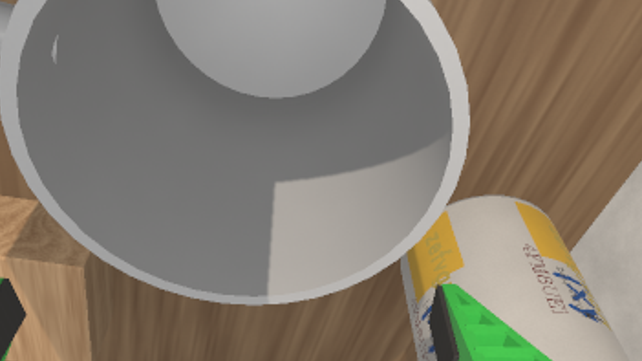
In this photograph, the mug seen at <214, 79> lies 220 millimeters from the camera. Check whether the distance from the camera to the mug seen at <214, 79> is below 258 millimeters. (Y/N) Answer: Y
